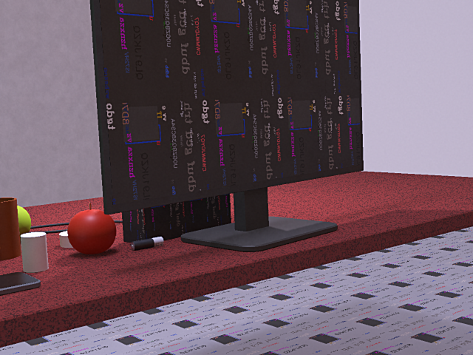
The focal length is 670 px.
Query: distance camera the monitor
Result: 101.6 cm
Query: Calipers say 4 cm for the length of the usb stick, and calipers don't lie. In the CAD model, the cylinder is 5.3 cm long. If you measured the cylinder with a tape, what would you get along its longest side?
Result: 5.3 cm
